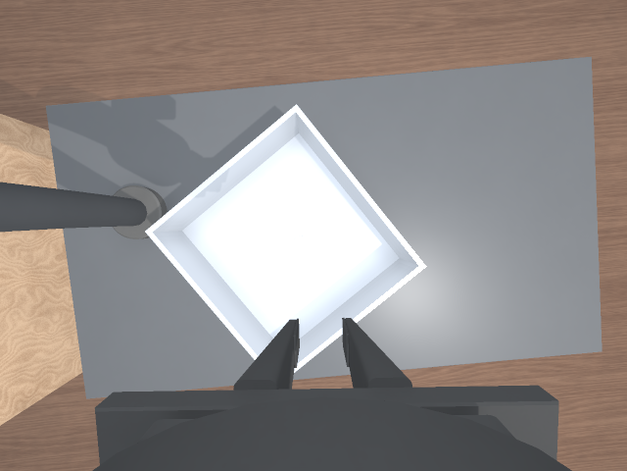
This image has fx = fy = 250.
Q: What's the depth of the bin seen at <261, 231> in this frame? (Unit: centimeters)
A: 43.2 cm
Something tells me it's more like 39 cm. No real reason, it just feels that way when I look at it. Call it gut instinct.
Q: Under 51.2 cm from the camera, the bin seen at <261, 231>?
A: yep
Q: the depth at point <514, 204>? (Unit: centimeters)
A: 43.5 cm
